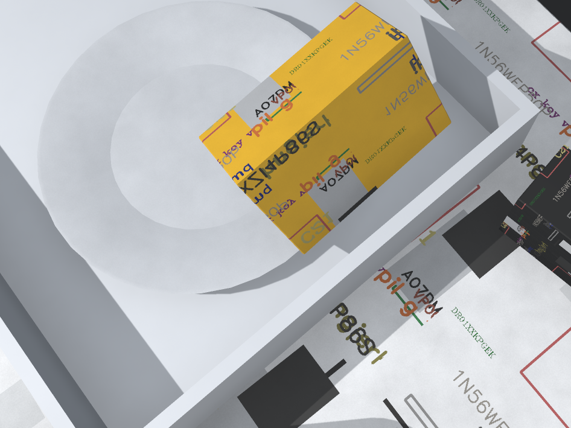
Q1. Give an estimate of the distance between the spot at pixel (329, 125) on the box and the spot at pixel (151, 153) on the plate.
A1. 19.3 centimetres

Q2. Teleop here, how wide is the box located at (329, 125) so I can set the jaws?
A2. 15.1 centimetres

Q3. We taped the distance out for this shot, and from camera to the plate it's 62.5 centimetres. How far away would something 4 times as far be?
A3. 250 centimetres

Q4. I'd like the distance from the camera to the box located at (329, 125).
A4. 50.6 centimetres

